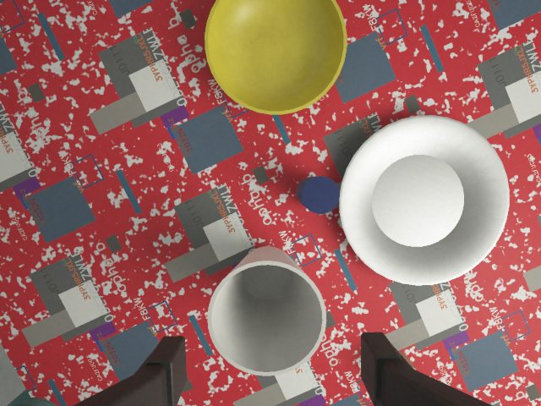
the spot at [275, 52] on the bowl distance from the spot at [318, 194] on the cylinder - 6 in
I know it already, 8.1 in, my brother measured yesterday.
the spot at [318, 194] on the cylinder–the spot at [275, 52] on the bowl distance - 8.1 in
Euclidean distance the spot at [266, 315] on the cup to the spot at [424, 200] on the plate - 10.6 in
